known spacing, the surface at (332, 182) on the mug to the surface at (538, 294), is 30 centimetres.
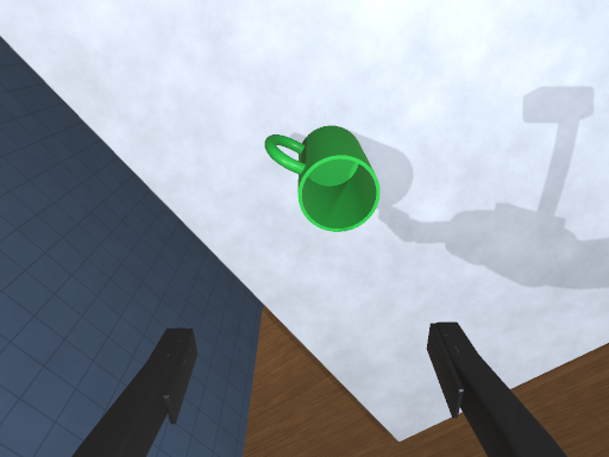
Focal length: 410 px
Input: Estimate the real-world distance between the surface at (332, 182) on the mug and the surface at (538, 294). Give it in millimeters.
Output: 300 mm
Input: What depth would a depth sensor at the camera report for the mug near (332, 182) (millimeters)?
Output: 432 mm
